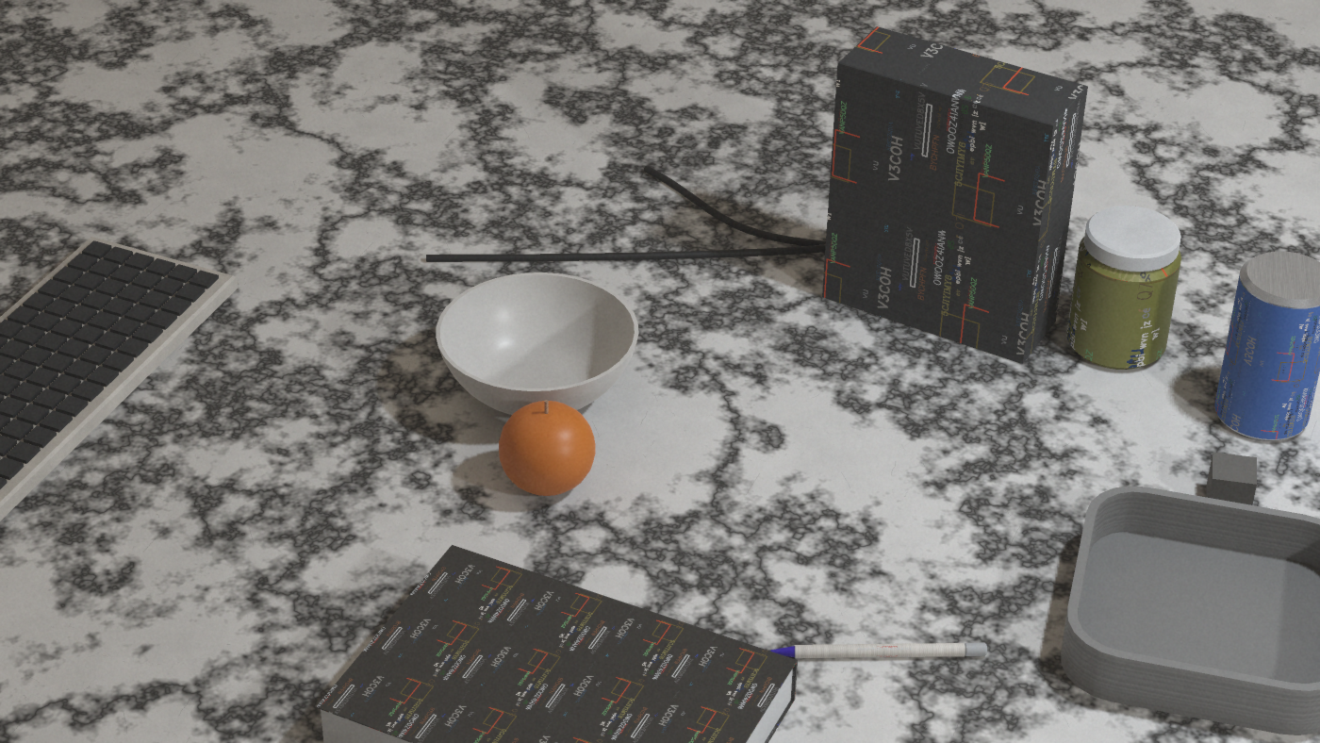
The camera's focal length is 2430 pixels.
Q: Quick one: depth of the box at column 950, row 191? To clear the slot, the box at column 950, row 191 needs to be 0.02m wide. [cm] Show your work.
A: Physical size: about 17.5 cm
Edge pixels: (830, 178), (1070, 211)
Apparent size = sqrt((1070 - 830)^2 + (211 - 178)^2) = 242 px
Distance from the camera = focal length * physical size / apparent size = 2430 * 17.5 / 242 = 175.7 cm
